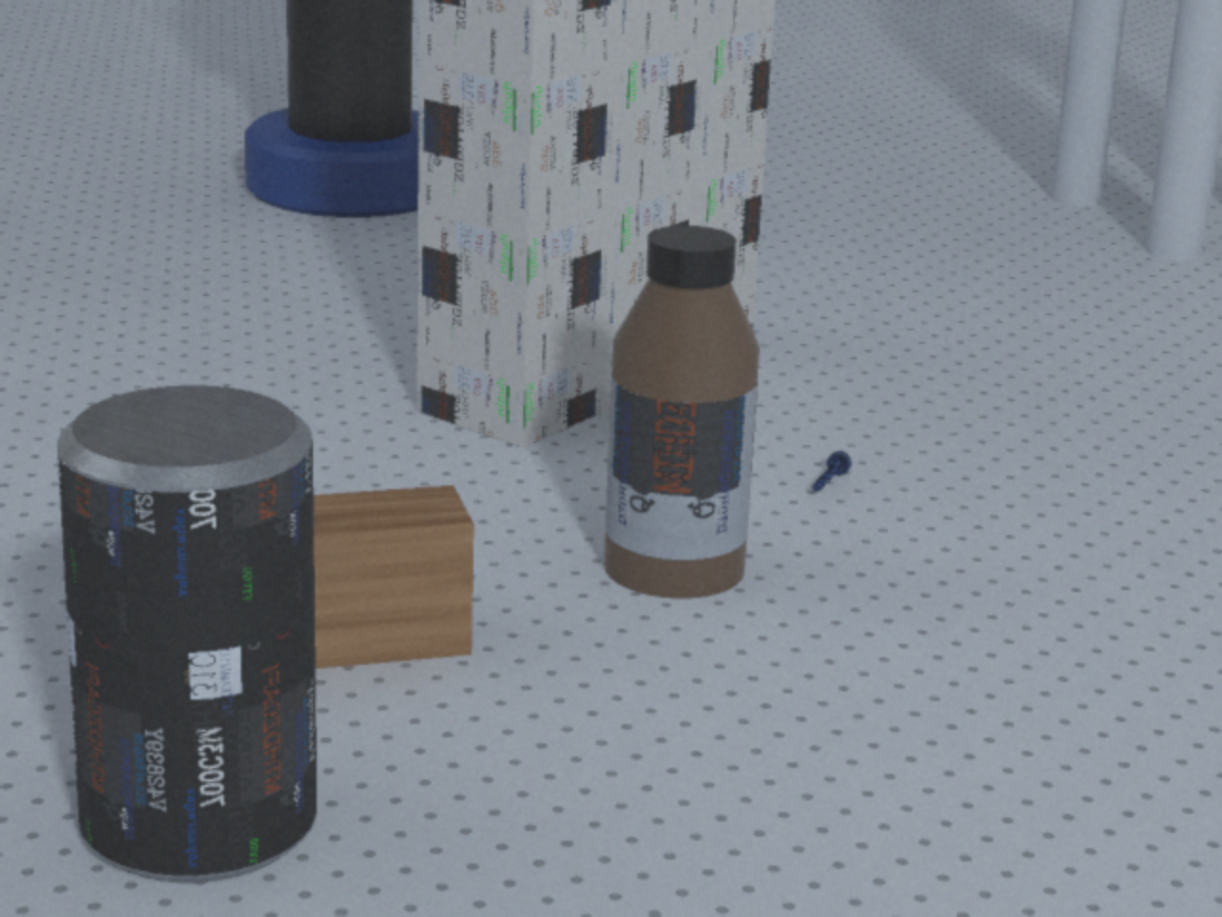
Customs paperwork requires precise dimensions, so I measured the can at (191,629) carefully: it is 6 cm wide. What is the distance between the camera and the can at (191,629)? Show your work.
True size = 6.0 cm (your figure)
Endpoints: (69, 636), (313, 631)
Size in pixels = √((313 - 69)² + (636 - 631)²) = 244 px
Focal length ≈ 2290 px
Distance = focal length · true size / size in pixels = 2290 · 6.0 / 244 = 56.3 cm
